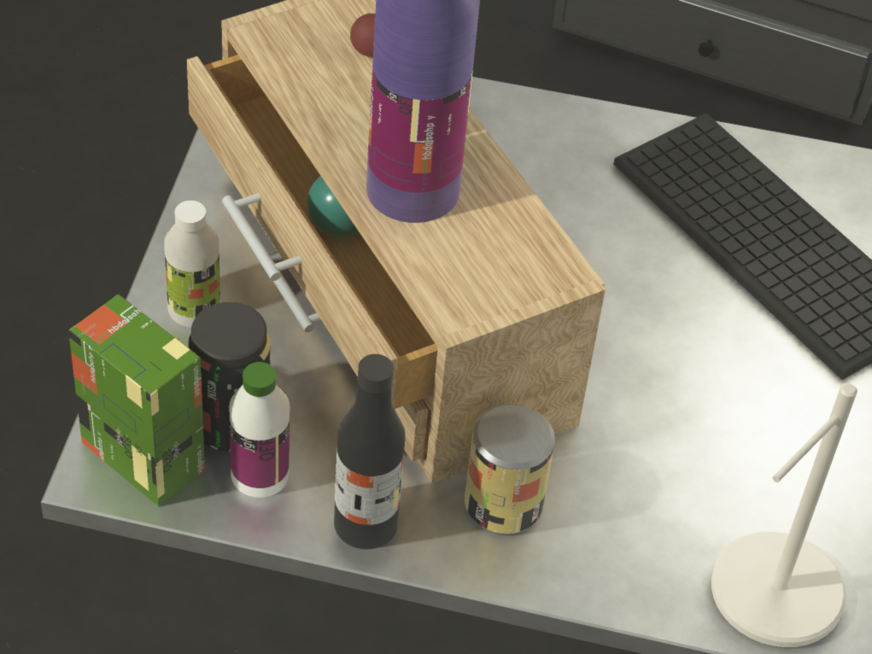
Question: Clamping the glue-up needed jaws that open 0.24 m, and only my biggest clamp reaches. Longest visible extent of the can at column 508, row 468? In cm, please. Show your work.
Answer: Distance from the camera: about 184.9 cm
Opposite edges: (496, 532), (519, 405)
Span in pixels = sqrt((519 - 496)^2 + (532 - 405)^2) = 129 px
Focal length: about 2010 px
Physical span = distance from the camera * span in pixels / focal length = 184.9 * 129 / 2010 = 11.9 cm
